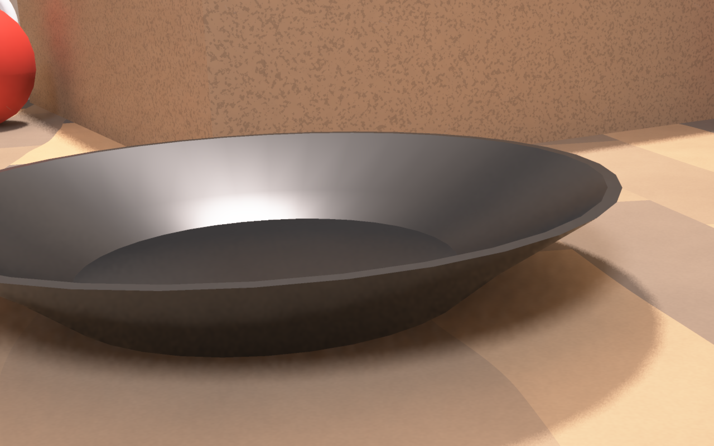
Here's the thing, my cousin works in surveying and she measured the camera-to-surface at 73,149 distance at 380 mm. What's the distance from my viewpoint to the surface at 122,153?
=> Roughly 235 mm
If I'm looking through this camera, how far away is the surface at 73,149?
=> 380 mm
